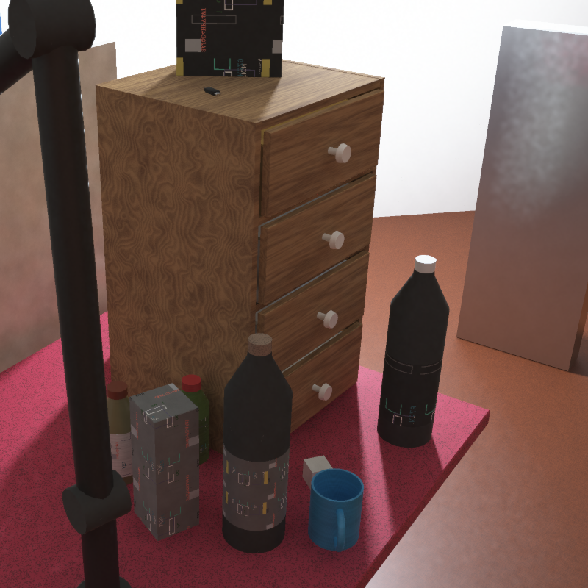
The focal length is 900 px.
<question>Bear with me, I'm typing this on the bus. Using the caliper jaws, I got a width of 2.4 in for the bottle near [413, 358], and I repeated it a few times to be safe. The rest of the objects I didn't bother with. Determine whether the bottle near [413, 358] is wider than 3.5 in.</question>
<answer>Nope.</answer>
